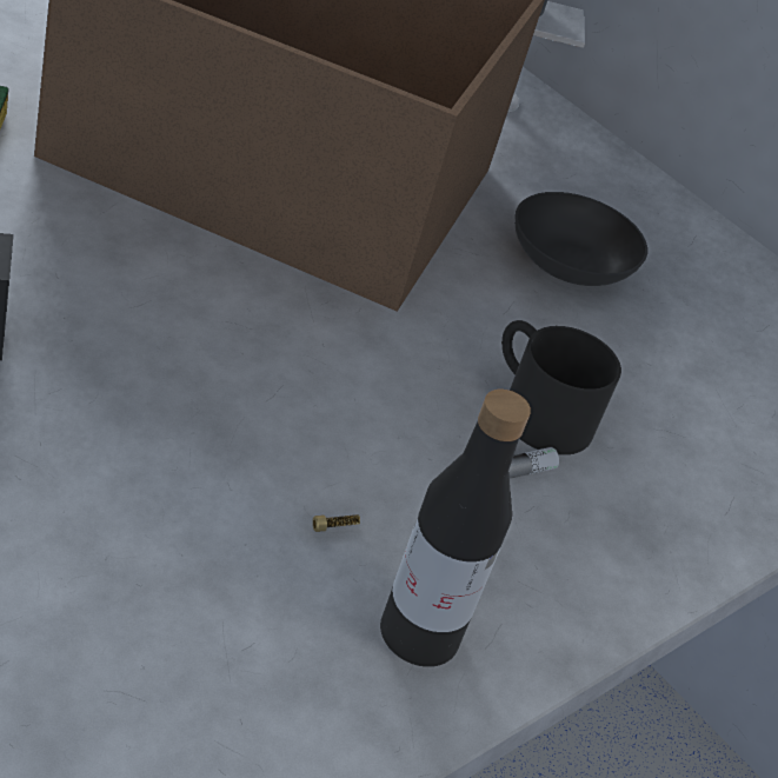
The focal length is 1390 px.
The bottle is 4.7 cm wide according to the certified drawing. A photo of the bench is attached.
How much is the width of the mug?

6.8 cm

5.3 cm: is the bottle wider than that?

No.

